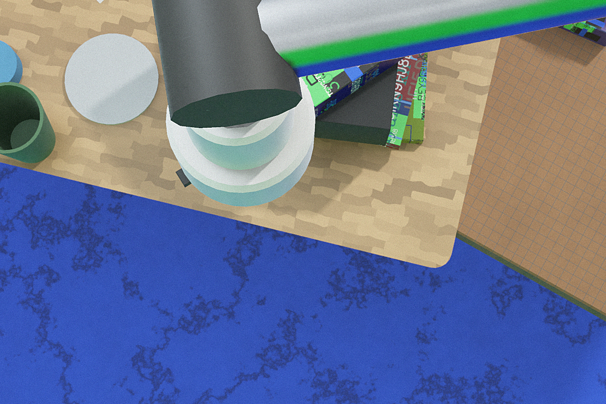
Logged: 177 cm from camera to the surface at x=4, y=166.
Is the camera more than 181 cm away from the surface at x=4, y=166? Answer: no
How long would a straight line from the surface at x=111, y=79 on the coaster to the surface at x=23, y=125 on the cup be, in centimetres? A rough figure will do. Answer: 9 cm
